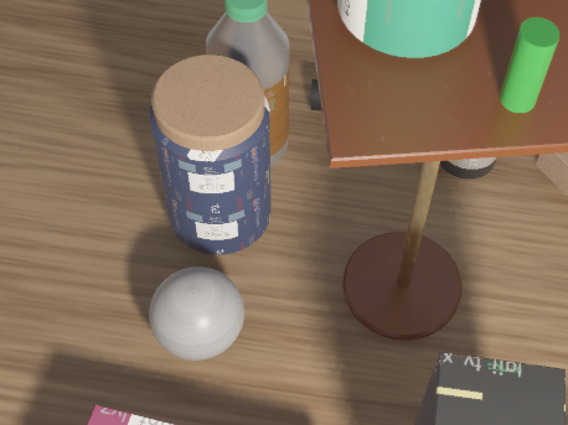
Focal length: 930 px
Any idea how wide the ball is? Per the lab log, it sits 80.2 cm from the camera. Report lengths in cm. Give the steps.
Distance = 80.2 cm, as given
Edges: (149, 313), (243, 313)
Apparent size = 243 − 149 = 94 px
True size = distance × apparent size ÷ focal length = 80.2 × 94 ÷ 930 = 8.1 cm
